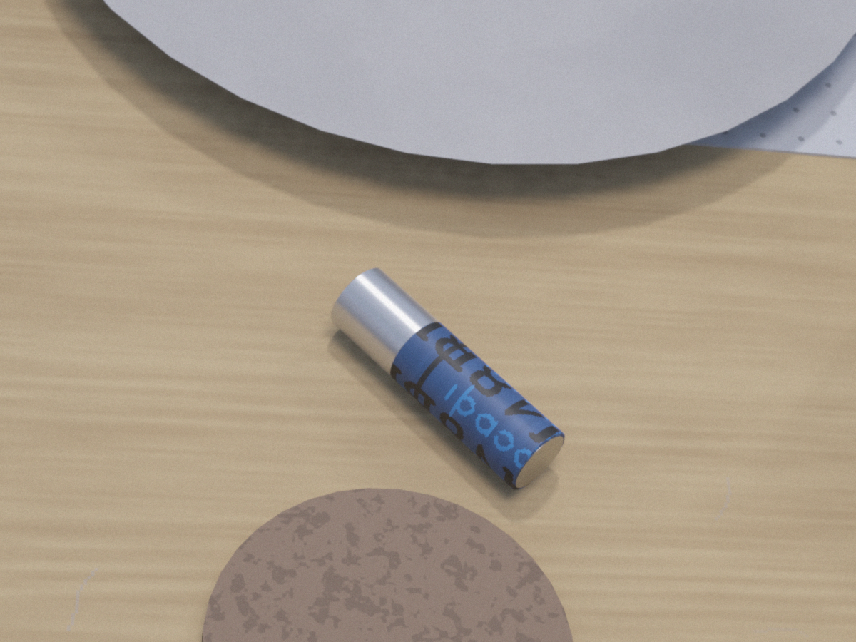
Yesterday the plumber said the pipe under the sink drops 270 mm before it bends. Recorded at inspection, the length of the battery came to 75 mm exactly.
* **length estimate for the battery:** 75 mm
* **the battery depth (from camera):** 563 mm
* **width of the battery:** 20 mm
